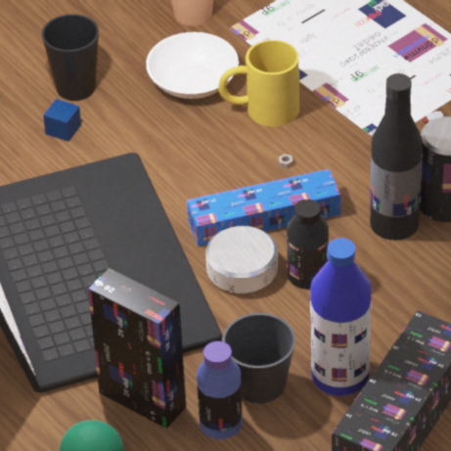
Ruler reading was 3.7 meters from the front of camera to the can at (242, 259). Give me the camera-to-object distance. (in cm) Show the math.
Distance ≈ 370.0 cm (given)
Answer: 370.0 cm
